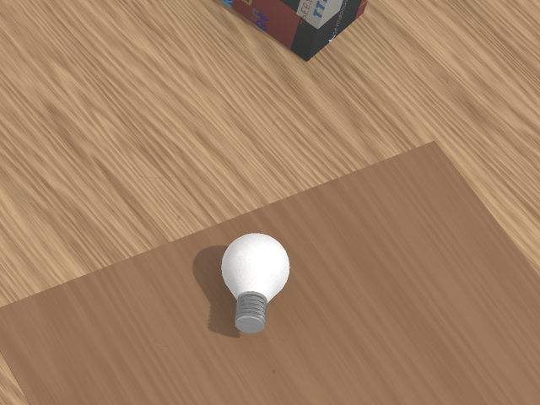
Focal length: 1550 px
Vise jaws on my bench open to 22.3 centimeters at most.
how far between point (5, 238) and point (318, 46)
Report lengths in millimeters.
207 millimetres
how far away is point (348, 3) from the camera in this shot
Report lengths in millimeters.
819 millimetres
